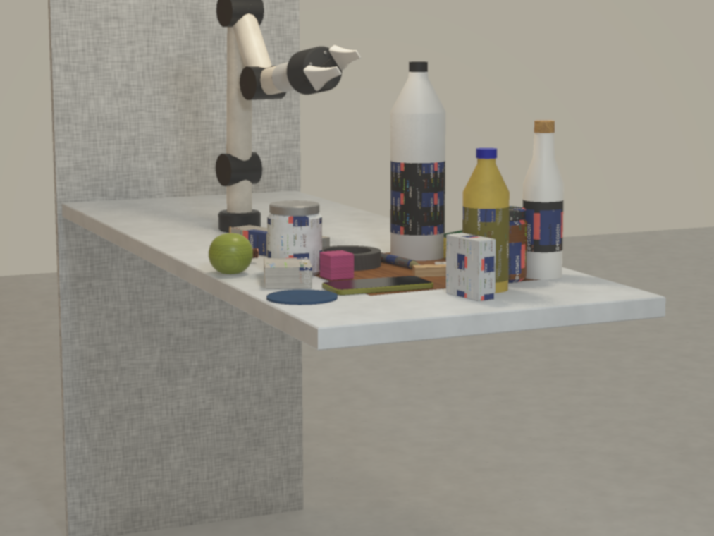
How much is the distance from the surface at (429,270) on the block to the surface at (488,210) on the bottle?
19 cm
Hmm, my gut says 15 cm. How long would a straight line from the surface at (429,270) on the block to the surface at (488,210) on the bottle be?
19 cm
